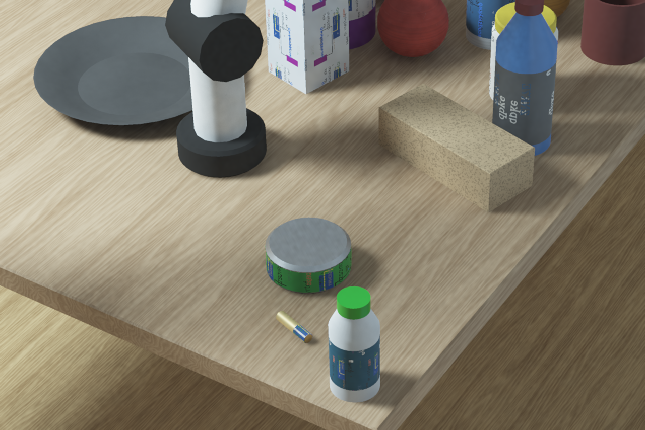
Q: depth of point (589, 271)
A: Approximately 2.6m
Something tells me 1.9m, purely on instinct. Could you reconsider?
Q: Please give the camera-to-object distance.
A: Approximately 2.6m
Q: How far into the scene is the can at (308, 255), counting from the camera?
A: Approximately 1.7m
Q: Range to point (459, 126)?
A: Approximately 1.8m
